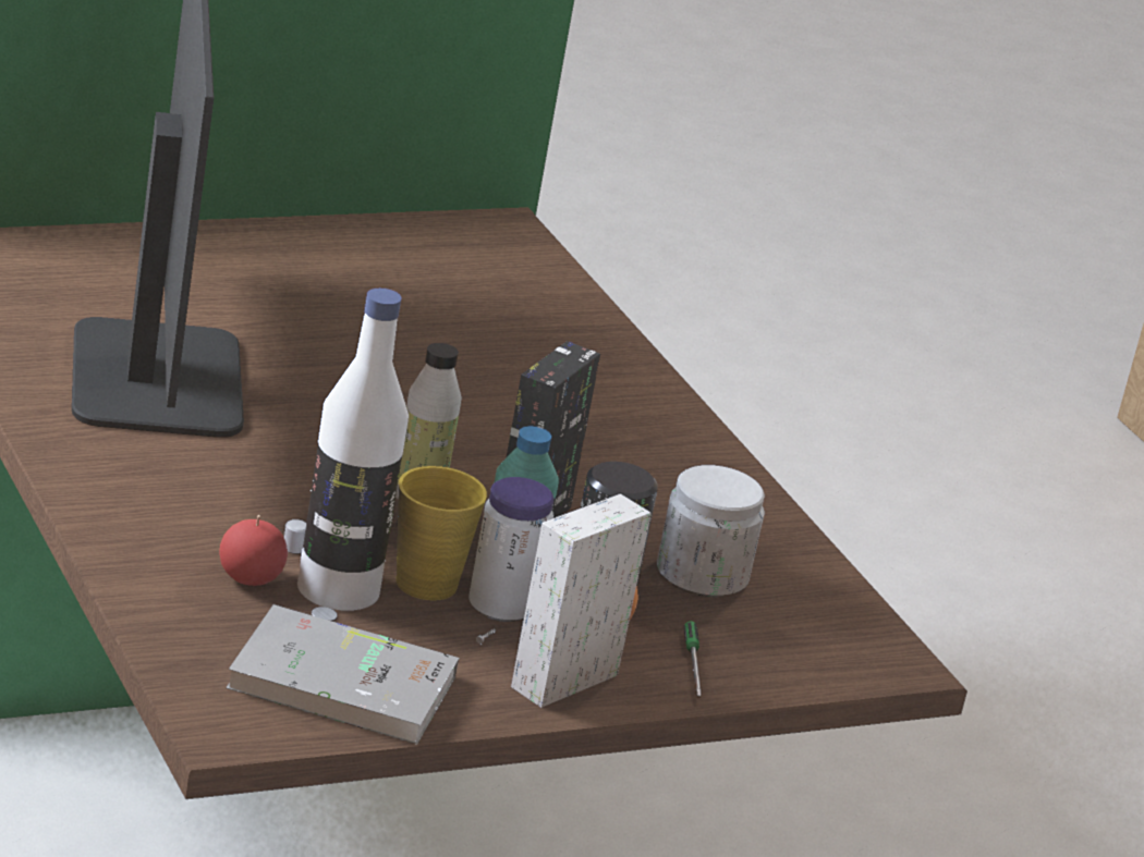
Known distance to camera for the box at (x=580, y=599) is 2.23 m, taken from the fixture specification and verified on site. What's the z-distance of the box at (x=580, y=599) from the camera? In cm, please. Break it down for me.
Depth: about 223.0 cm (from the question)
Answer: 223.0 cm
